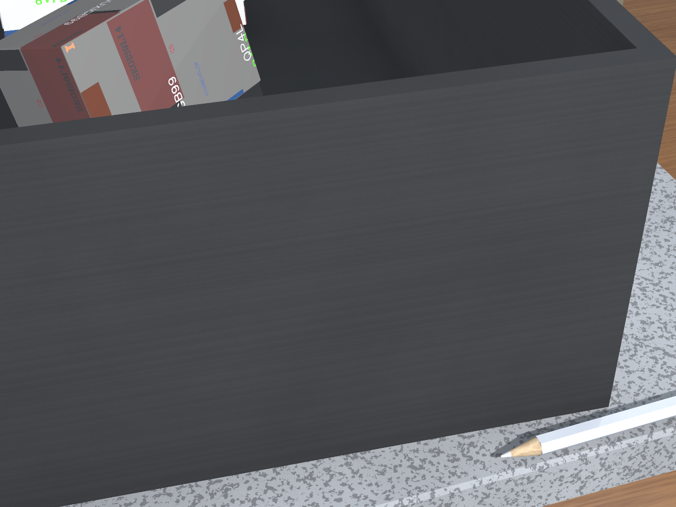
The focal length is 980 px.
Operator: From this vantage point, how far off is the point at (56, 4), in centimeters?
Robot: 68.6 cm.
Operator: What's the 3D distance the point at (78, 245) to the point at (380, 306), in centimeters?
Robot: 11.4 cm.
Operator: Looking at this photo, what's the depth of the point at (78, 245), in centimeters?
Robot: 32.8 cm.
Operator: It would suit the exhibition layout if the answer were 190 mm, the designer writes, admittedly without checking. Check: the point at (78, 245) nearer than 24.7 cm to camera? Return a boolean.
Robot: False
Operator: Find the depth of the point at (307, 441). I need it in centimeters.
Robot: 41 cm.
